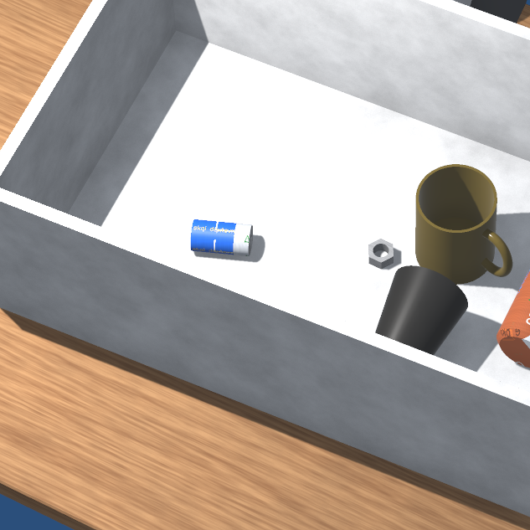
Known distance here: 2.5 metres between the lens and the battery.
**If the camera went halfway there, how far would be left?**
1.25 metres

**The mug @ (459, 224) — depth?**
2.53 metres

